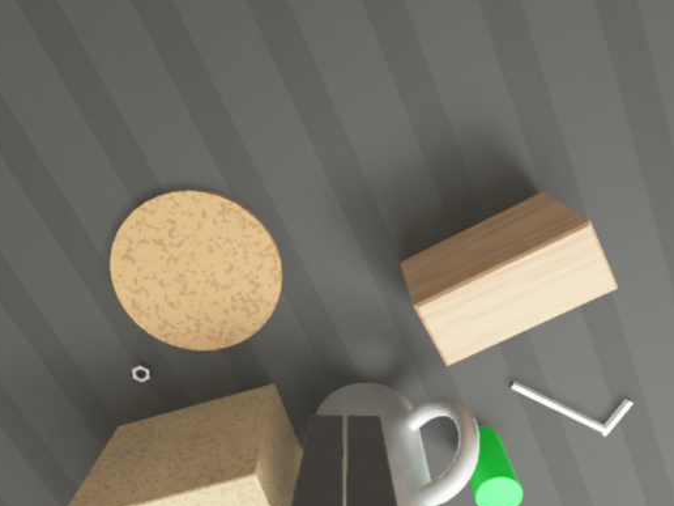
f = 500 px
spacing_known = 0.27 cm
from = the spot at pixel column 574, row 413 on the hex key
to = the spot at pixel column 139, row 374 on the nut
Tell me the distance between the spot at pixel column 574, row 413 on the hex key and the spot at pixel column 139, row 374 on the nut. It looks closer to 0.27 meters, so I'd double-check that 0.27 cm.
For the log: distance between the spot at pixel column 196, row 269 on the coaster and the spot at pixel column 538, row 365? ~0.21 meters
